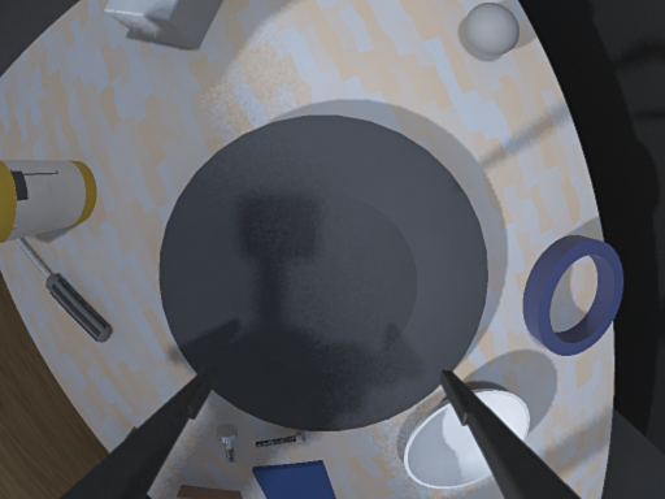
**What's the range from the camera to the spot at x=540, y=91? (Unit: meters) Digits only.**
0.215

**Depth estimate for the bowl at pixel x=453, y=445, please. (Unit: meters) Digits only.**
0.271

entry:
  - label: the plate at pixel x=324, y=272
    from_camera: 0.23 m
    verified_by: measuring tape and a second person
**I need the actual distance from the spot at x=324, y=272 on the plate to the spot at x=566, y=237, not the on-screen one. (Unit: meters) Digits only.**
0.195

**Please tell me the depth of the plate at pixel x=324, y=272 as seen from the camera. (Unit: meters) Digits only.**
0.23

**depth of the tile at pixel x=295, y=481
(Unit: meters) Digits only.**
0.266

